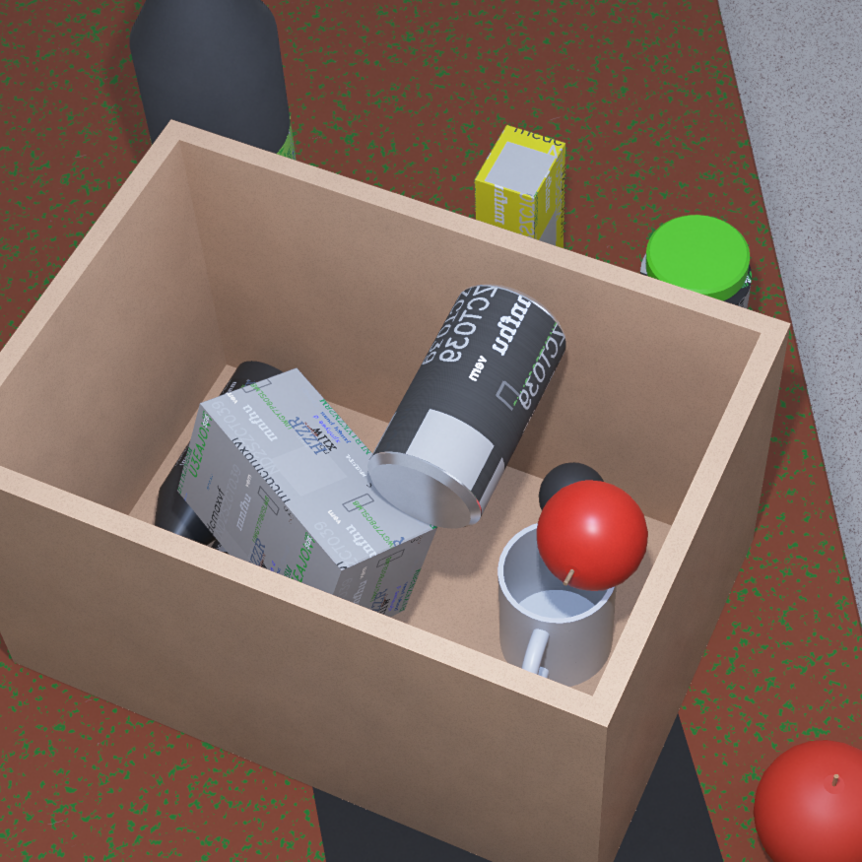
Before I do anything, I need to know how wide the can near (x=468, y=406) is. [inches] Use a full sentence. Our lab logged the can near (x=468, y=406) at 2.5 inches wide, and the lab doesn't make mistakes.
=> The true width of the can near (x=468, y=406) is 2.5 inches.
